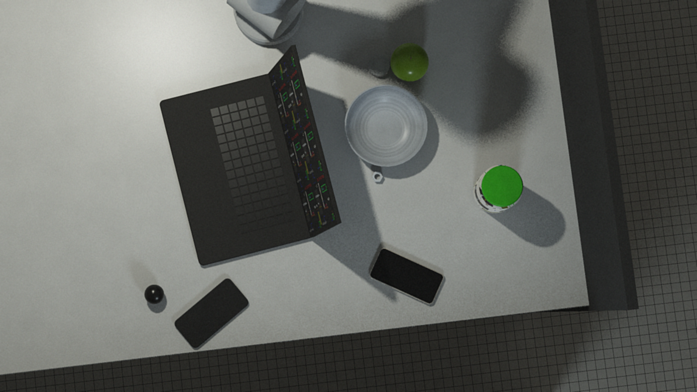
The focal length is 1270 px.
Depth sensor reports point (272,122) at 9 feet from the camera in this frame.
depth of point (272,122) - 9 feet
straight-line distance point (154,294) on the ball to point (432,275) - 2 feet
